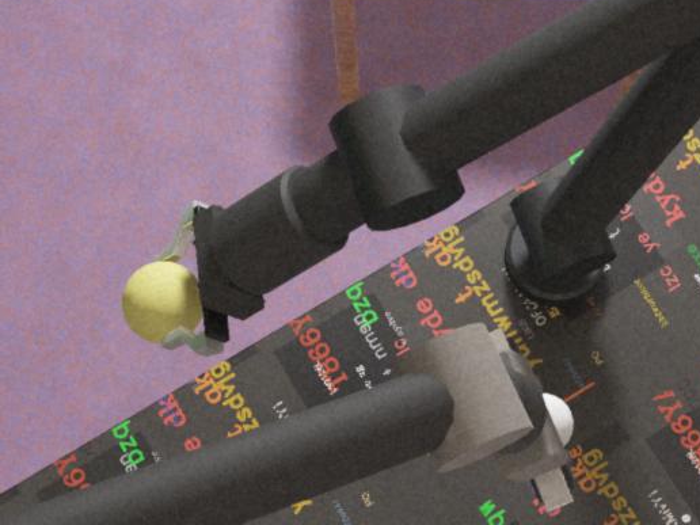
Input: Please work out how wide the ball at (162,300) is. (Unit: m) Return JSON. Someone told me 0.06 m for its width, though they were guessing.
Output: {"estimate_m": 0.05}
